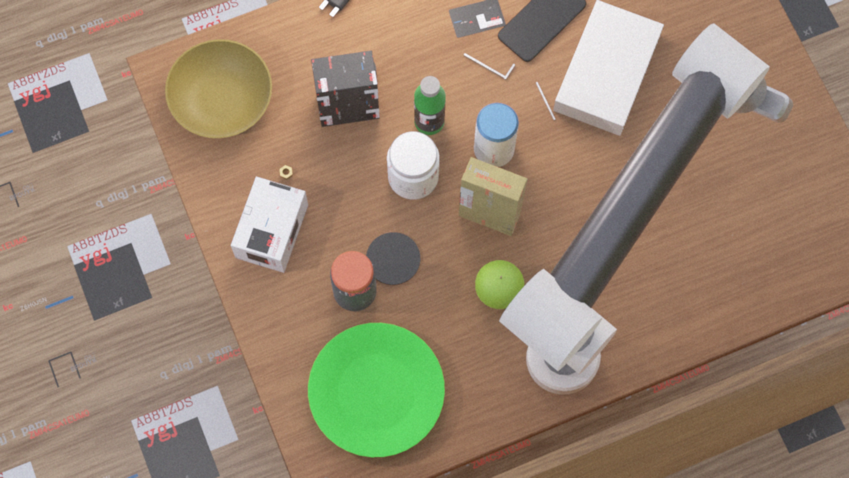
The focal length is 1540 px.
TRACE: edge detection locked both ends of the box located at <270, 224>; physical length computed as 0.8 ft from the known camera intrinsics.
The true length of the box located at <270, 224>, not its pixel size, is 0.8 ft.
